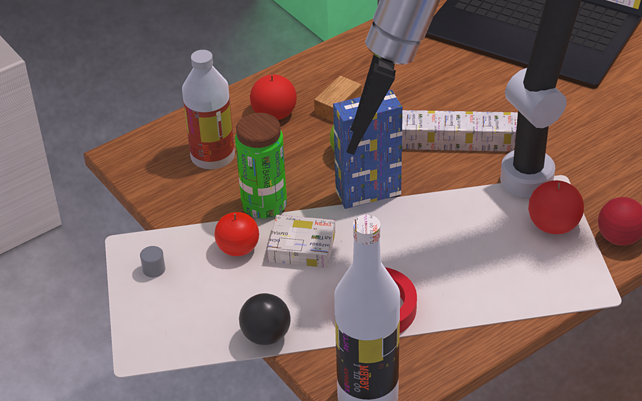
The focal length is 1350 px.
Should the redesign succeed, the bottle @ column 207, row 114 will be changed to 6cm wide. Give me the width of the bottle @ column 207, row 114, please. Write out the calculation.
Depth: about 194.1 cm
Endpoints: (184, 112), (230, 106)
Size in the image = sqrt((230 - 184)^2 + (112 - 106)^2) = 46 px
True size = depth * size in the image / focal length = 194.1 * 46 / 1350 = 6.6 cm
